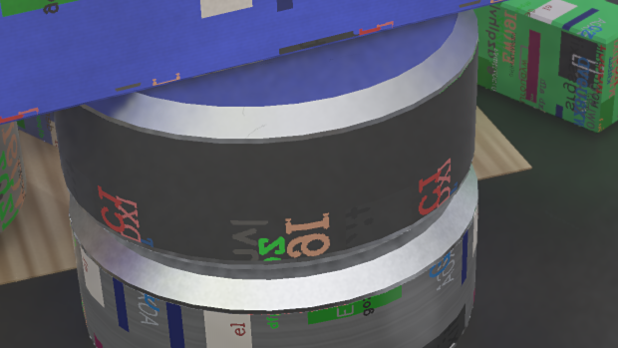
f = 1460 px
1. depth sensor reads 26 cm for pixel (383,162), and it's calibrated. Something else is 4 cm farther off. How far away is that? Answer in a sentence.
That comes to 30 cm.
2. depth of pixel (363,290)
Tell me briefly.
26.9 cm.
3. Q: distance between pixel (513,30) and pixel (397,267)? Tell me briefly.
Straight line: 12.4 cm.
